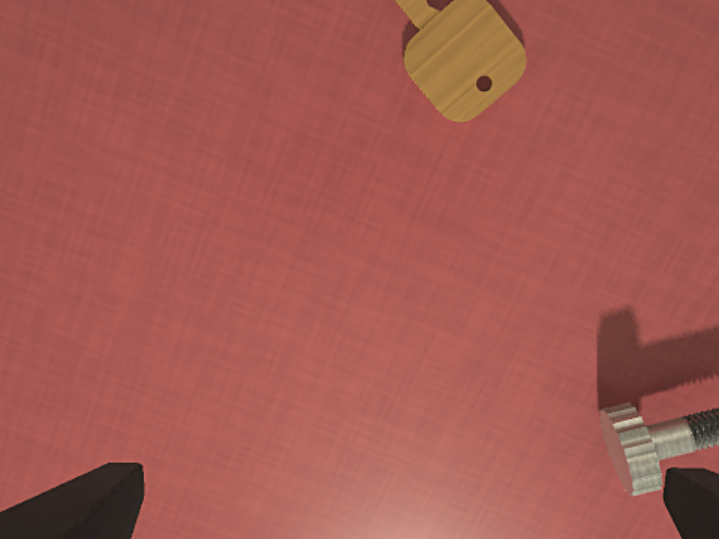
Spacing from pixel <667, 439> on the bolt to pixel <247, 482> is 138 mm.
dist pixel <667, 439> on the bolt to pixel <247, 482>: 138 mm
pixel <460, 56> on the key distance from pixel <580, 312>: 90 mm
